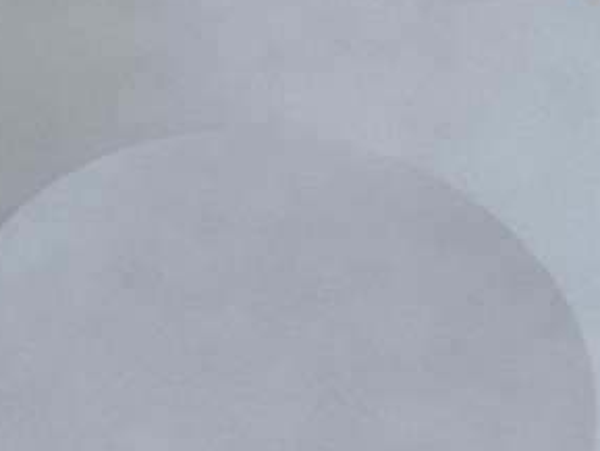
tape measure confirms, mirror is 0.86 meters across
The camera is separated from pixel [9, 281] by 0.245 meters.
